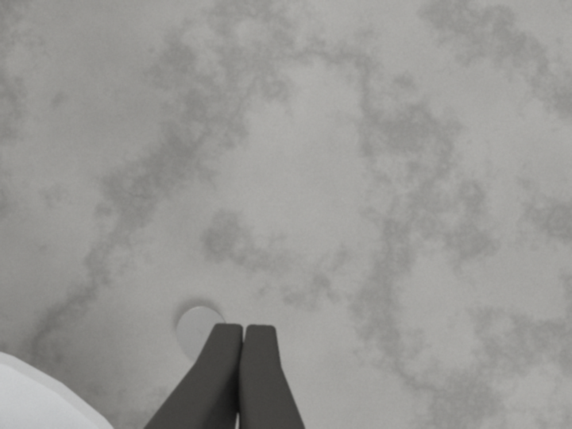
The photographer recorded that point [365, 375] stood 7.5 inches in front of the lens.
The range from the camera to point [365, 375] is 7.5 inches.
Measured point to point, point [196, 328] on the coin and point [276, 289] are 1.2 inches apart.
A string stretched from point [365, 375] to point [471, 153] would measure 3.5 inches.
